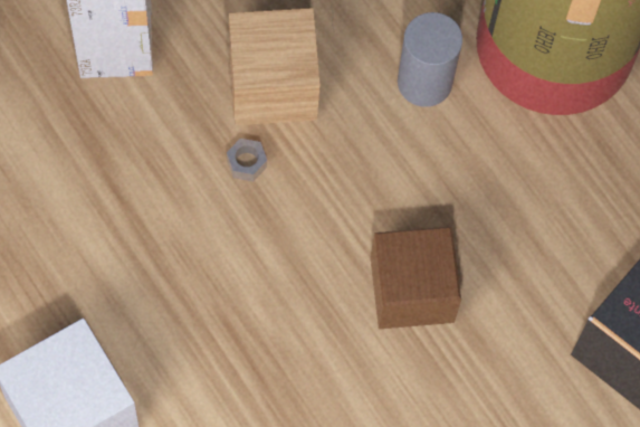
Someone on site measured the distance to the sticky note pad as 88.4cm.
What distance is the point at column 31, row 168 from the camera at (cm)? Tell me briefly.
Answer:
107.6cm or so.
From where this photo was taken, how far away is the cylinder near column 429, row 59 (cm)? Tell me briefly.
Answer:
Close to 104.9cm.
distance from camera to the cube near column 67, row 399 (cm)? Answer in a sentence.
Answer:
I'd say 97.6cm.
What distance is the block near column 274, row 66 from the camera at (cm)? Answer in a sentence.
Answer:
I'd estimate 105.3cm.
